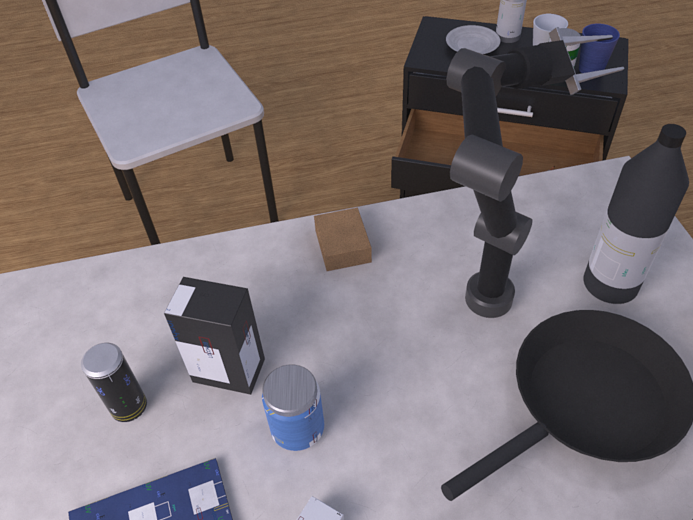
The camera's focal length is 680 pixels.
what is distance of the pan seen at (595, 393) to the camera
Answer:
0.966 m
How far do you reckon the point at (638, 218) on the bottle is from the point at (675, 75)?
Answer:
2.08 m
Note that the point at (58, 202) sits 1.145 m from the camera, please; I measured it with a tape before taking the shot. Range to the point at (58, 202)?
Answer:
1.145 m
